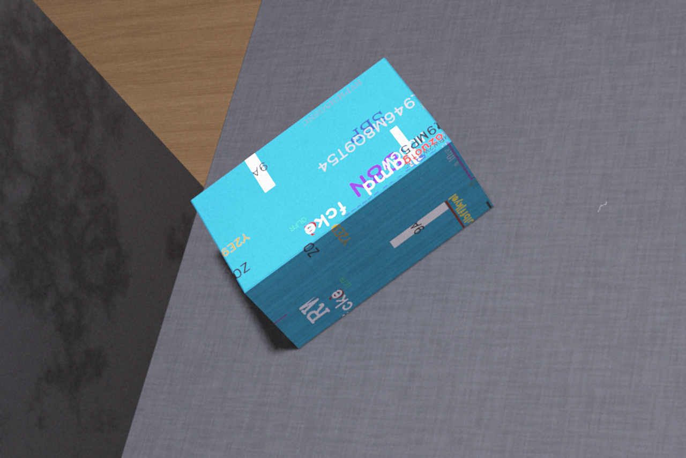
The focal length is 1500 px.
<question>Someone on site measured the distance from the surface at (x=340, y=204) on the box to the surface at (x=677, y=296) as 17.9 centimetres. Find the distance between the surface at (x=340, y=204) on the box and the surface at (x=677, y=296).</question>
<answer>17.9 centimetres</answer>
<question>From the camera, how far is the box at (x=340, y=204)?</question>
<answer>79.1 centimetres</answer>
